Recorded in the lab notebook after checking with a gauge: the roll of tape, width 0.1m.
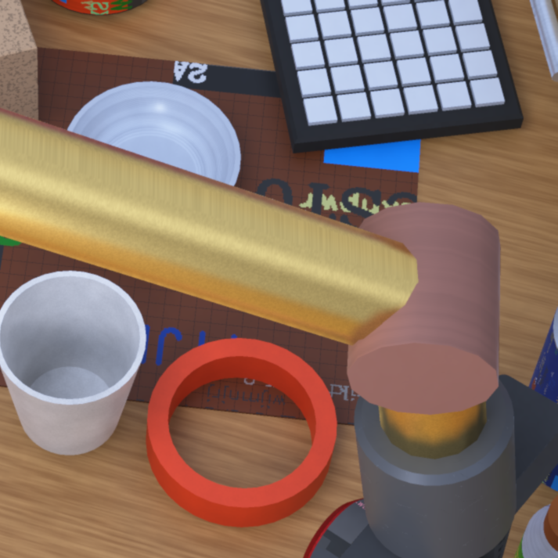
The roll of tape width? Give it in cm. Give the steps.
Real size = 10.0 cm (as stated)
Answer: 10.0 cm
